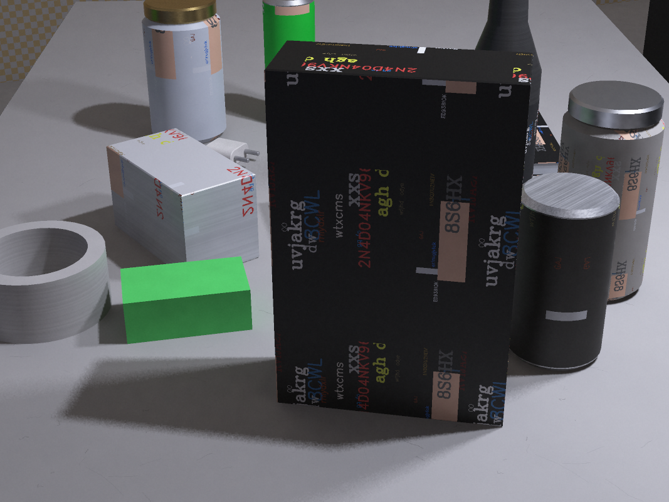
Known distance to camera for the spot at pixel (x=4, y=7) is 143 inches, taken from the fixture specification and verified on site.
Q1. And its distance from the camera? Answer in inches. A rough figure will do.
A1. 143 inches

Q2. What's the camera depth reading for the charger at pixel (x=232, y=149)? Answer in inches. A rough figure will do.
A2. 41 inches

